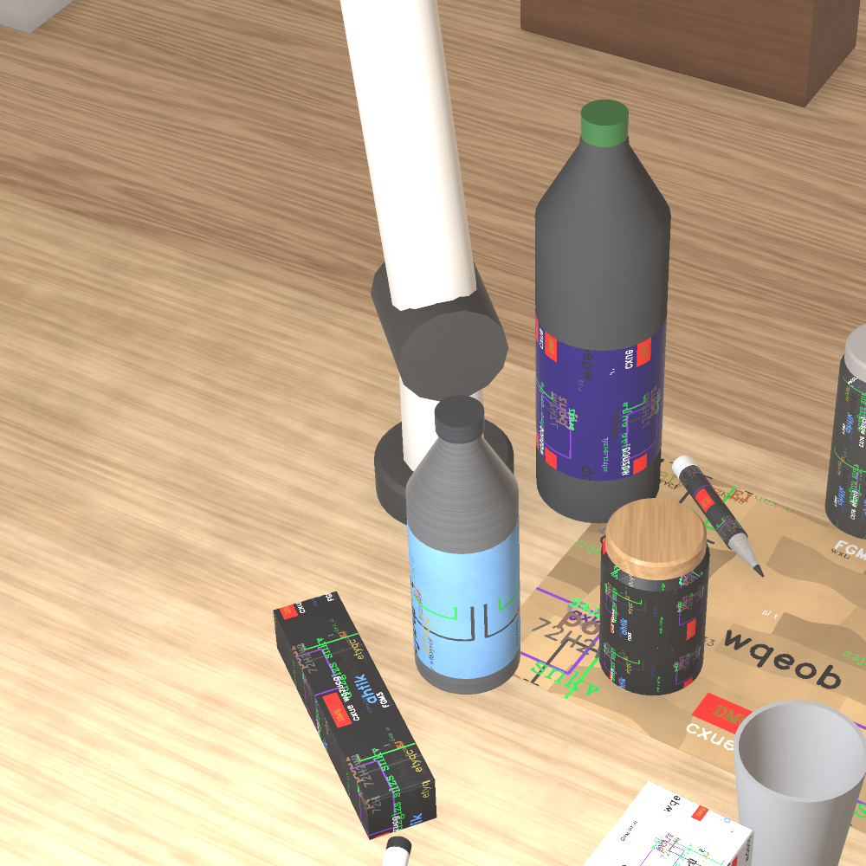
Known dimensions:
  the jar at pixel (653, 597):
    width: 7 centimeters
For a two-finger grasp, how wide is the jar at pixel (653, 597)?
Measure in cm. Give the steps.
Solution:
Real size ≈ 7.0 cm, as given
Answer: 7.0 cm
